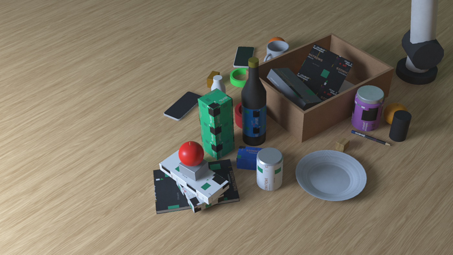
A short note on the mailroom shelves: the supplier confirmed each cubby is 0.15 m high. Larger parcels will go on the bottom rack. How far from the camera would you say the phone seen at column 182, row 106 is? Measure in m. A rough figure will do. ~1.7 m
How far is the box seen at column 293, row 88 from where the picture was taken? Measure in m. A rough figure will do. ~1.6 m
